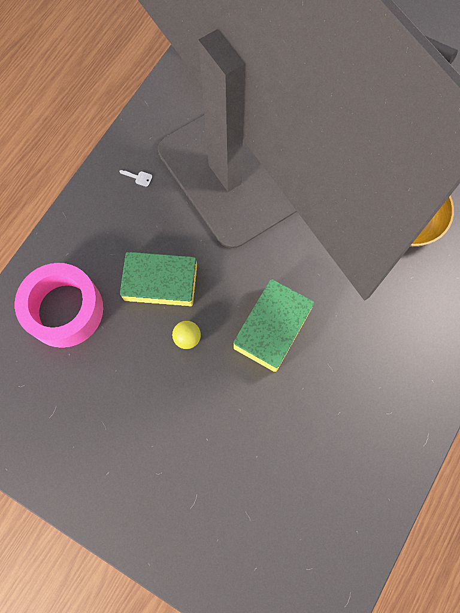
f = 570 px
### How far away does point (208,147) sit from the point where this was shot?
83 cm

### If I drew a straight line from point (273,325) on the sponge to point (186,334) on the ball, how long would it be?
12 cm

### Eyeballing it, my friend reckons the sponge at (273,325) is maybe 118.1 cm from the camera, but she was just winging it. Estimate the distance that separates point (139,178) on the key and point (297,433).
45.5 cm

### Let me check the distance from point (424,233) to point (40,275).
56.5 cm

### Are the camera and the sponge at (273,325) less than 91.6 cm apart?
Yes

